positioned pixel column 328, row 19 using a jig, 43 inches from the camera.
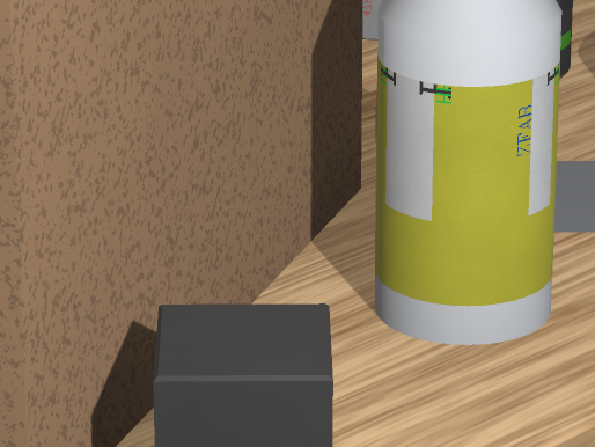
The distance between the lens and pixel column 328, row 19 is 43 inches.
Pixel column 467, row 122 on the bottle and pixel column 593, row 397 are 4 inches apart.
